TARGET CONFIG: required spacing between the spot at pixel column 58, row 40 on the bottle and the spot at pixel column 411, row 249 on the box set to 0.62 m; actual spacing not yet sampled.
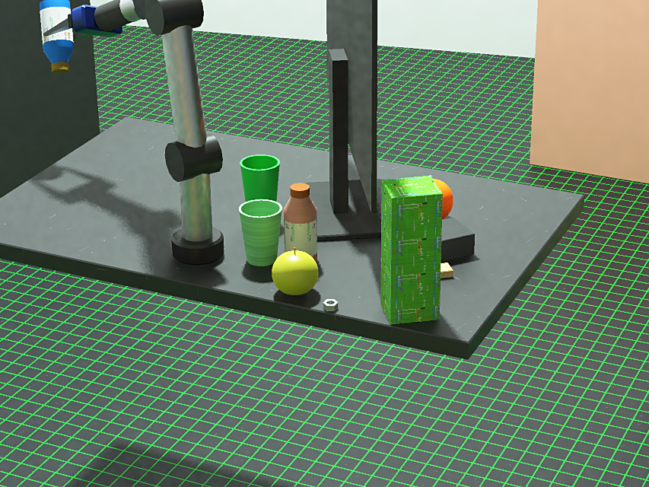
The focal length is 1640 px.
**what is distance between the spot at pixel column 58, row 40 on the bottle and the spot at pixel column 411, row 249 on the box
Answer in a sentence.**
The 3D distance between the spot at pixel column 58, row 40 on the bottle and the spot at pixel column 411, row 249 on the box comes to 0.86 m.

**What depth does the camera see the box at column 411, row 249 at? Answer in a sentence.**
The box at column 411, row 249 has a depth from the camera of 2.37 m.

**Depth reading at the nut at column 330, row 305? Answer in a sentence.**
The nut at column 330, row 305 has a depth from the camera of 2.45 m.

